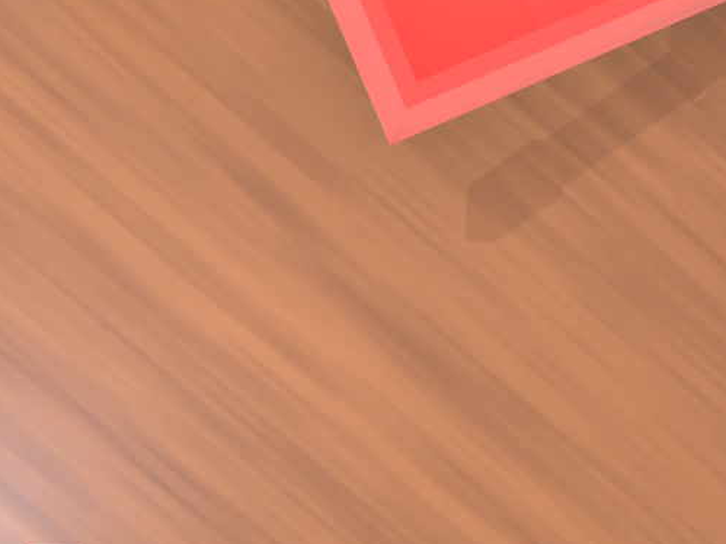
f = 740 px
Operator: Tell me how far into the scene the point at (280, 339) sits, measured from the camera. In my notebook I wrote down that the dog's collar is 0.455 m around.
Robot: 0.207 m
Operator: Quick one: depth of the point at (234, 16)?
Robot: 0.202 m
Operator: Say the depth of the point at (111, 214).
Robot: 0.205 m
